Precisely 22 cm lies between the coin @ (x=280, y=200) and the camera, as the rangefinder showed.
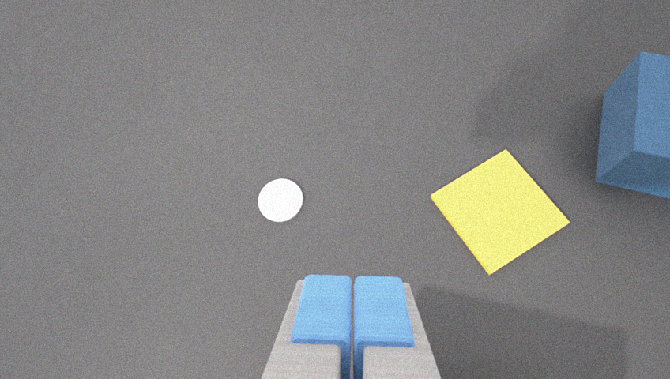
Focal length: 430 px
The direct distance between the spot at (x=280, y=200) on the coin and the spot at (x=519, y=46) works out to 16.2 cm.
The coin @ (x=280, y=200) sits 22 cm from the camera.
